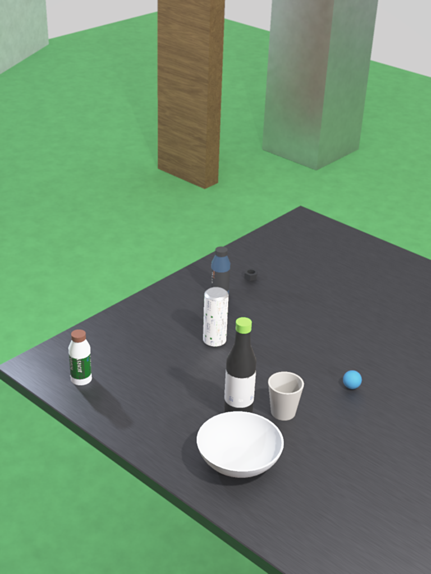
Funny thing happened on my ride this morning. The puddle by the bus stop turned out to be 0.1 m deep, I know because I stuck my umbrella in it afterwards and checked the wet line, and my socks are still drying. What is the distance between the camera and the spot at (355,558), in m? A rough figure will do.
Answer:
1.5
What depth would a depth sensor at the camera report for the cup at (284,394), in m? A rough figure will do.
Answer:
1.8
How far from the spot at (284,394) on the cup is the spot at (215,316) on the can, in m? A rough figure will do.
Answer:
0.3
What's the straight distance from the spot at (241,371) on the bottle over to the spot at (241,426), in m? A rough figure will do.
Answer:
0.1
